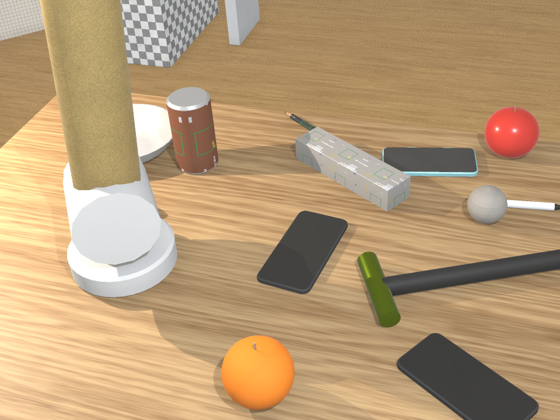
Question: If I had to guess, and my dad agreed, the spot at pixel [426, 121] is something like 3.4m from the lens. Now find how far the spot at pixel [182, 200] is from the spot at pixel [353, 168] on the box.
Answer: 0.259m

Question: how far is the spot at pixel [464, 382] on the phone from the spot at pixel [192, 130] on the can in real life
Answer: 0.545m

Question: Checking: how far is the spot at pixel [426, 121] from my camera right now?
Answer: 2.847m

